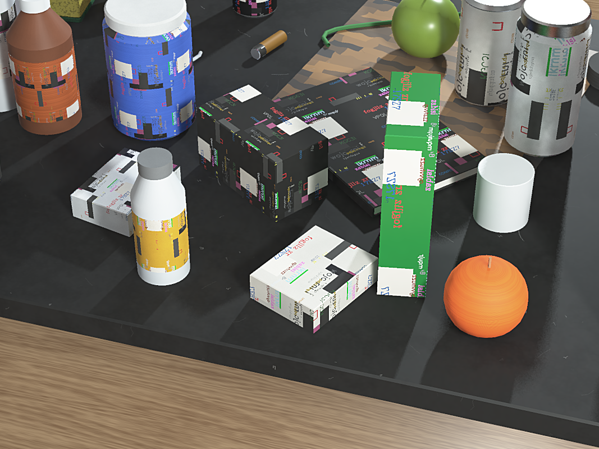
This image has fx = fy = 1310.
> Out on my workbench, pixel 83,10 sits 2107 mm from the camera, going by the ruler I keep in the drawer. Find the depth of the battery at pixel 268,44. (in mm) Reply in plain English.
The camera sees the battery at pixel 268,44 at a depth of 2018 mm.
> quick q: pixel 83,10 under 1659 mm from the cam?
no
